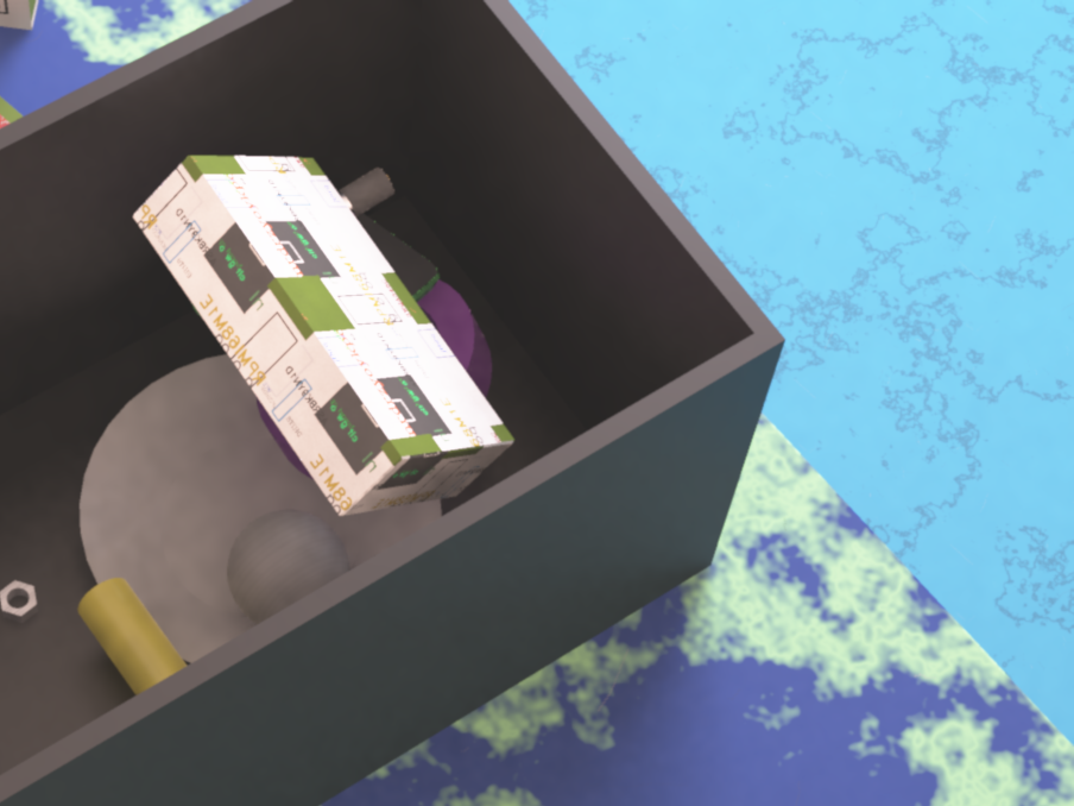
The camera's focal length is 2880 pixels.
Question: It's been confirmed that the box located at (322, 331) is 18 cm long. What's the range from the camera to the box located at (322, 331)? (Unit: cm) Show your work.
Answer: Real span ≈ 18.0 cm (from the question)
Opposite edges: (196, 156), (440, 497)
Span in the image = √((440 − 196)² + (497 − 156)²) = 419 px
Distance from the camera = focal length × real span ÷ span in the image = 2880 × 18.0 ÷ 419 = 123.7 cm
